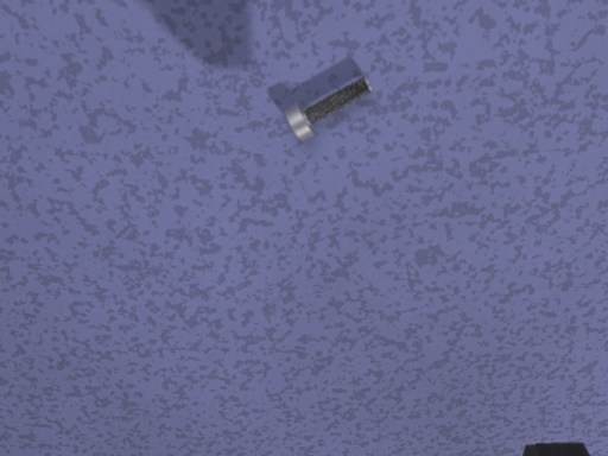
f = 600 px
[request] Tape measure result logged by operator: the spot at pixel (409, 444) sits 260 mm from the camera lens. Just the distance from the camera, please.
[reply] 260 mm
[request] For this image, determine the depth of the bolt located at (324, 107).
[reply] about 157 mm
